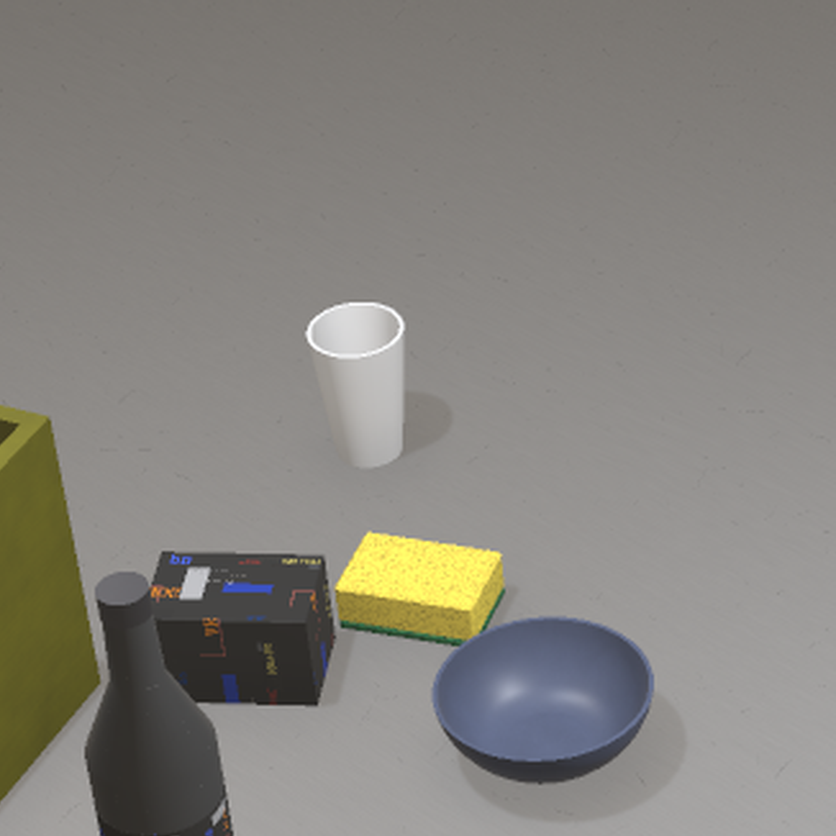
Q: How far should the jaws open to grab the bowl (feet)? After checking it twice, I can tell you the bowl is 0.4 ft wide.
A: 0.4
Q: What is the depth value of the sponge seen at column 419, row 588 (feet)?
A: 6.9
